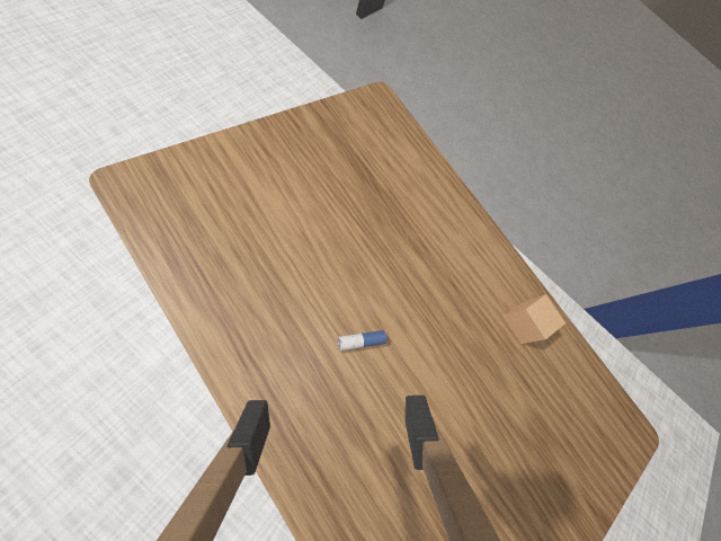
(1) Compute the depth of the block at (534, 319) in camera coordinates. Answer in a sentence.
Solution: Measured from the camera, the block at (534, 319) is 14.6 inches away.
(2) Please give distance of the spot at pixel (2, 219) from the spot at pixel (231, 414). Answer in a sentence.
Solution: Measured point to point, the spot at pixel (2, 219) and the spot at pixel (231, 414) are 10.7 inches apart.
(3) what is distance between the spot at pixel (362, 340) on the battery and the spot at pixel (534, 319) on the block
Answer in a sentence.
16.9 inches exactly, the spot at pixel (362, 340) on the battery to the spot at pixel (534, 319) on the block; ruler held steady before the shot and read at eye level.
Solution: Measured point to point, the spot at pixel (362, 340) on the battery and the spot at pixel (534, 319) on the block are 16.9 inches apart.
